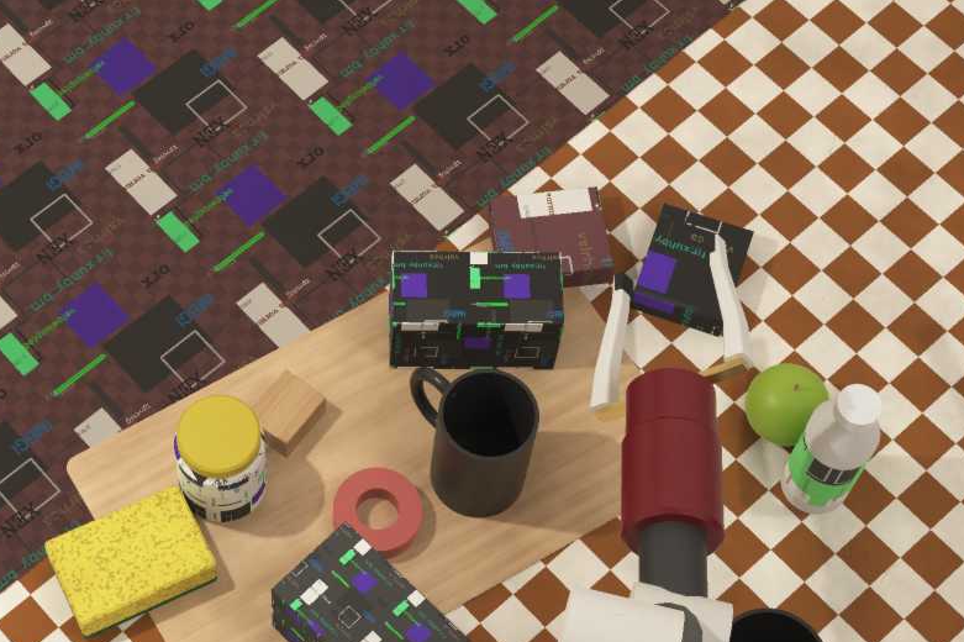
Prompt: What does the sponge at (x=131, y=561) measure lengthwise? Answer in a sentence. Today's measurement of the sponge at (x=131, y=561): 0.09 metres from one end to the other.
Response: Along its longest axis, the sponge at (x=131, y=561) measures 0.09 metres.

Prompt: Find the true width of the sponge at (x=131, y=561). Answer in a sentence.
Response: The width across the sponge at (x=131, y=561) works out to 0.06 metres.

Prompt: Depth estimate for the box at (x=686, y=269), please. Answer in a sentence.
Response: The depth at the box at (x=686, y=269) is 1.38 metres.

